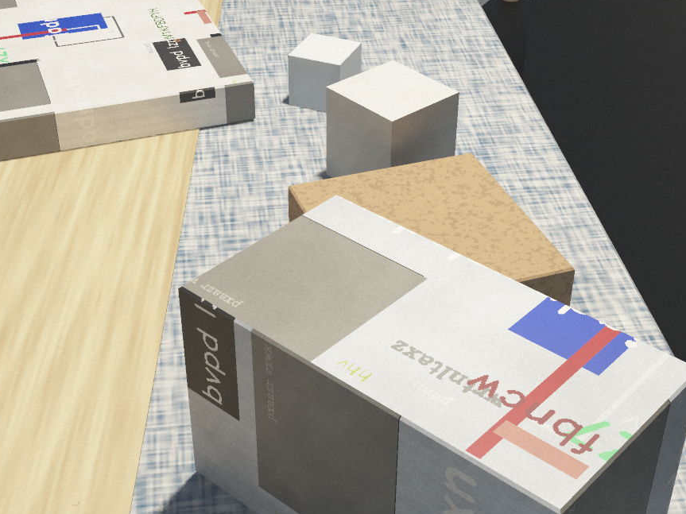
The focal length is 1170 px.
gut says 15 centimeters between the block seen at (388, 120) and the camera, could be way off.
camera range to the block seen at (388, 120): 48 centimeters
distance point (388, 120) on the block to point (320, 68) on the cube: 9 centimeters
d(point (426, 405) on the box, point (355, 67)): 31 centimeters
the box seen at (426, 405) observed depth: 29 centimeters
